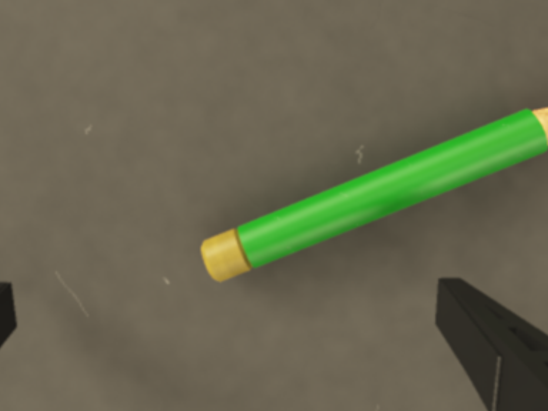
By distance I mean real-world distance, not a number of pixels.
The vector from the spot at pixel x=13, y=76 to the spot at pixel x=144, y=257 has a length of 5 cm.
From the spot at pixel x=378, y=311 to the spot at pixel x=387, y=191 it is 3 cm.
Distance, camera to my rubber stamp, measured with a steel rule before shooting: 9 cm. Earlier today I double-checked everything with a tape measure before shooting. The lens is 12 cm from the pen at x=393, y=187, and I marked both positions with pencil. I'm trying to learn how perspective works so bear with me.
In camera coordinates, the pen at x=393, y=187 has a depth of 12 cm.
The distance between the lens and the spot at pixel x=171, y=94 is 12 cm.
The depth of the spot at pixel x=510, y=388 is 10 cm.
